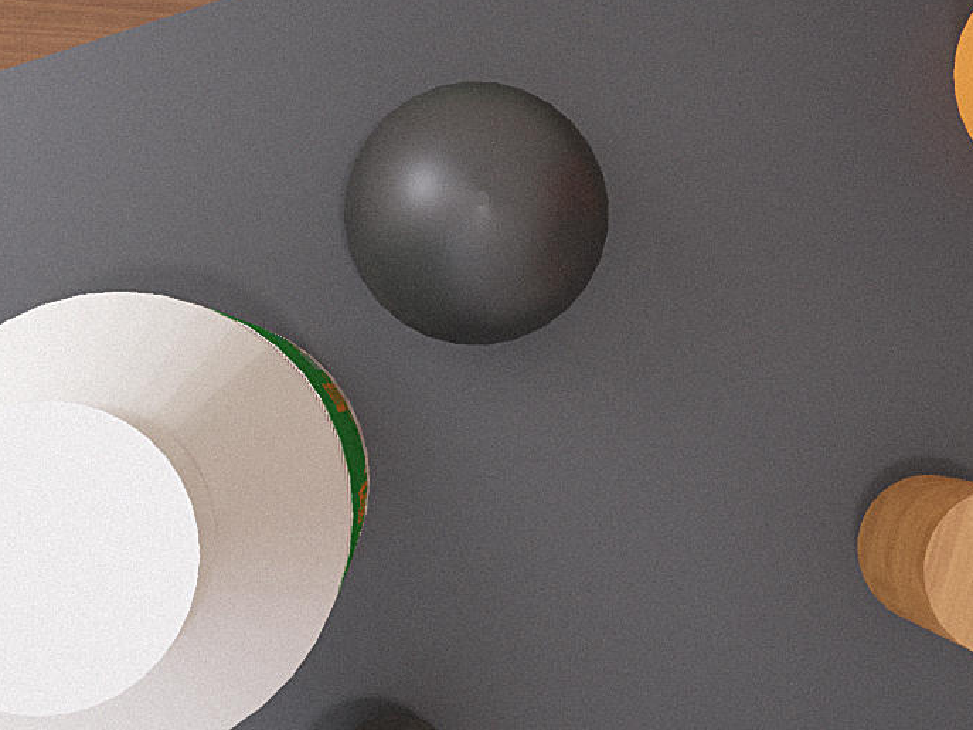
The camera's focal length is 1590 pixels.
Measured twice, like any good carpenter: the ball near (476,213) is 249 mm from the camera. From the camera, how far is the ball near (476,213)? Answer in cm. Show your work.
Depth = 24.9 cm (from the question)
There's nothing to calculate: the depth is 24.9 cm.
